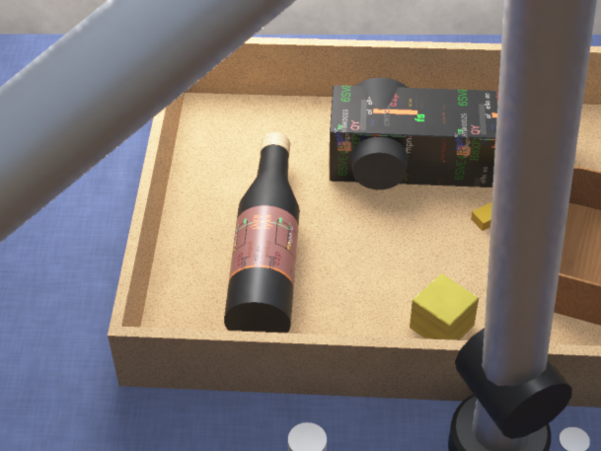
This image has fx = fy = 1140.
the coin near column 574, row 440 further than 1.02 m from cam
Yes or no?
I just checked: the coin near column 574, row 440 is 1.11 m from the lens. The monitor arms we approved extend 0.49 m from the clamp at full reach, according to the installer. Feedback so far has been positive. yes
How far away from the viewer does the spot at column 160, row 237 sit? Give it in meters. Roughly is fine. 1.29
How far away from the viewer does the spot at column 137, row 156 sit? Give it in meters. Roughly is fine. 1.38
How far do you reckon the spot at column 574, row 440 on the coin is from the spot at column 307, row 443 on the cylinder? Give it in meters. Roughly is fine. 0.26
